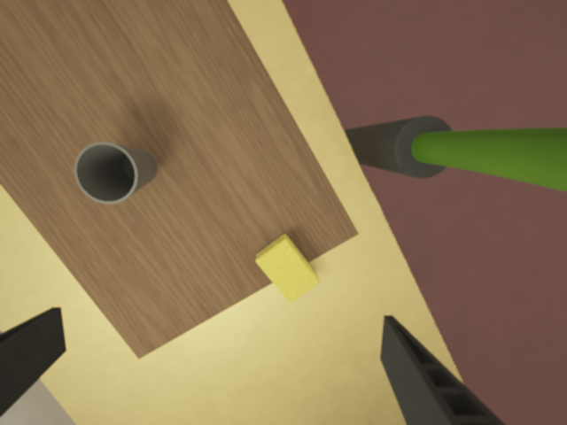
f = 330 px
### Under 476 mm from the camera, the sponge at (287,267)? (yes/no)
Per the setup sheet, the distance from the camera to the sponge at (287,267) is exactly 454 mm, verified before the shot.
Yes.

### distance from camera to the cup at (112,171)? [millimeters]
It's 425 mm away.

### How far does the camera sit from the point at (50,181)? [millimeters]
That's 453 mm.

